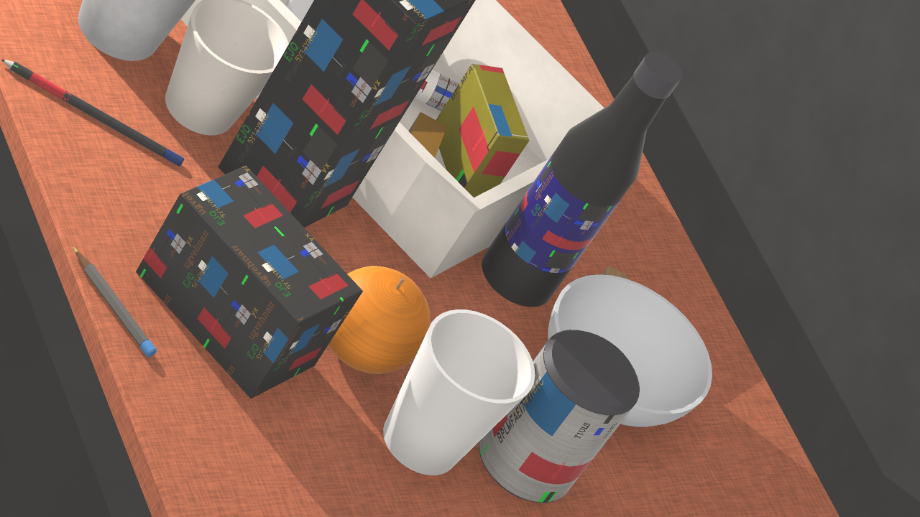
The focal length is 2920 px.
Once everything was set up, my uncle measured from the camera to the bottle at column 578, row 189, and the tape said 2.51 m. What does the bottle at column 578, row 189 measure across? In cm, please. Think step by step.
Depth = 251.0 cm, as given
Edges: (552, 153), (620, 201)
Apparent size = sqrt((620 - 552)^2 + (201 - 153)^2) = 83 px
Actual size = depth * apparent size / focal length = 251.0 * 83 / 2920 = 7.1 cm
